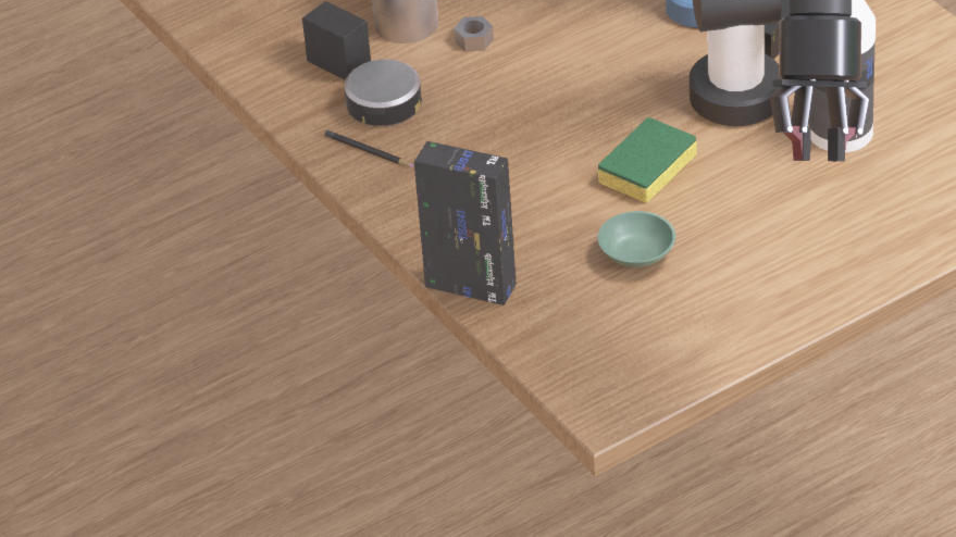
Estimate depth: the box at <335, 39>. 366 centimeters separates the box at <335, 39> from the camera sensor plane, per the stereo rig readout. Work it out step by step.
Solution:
Distance from the camera ≈ 366.0 cm (from the question)
Answer: 366.0 cm
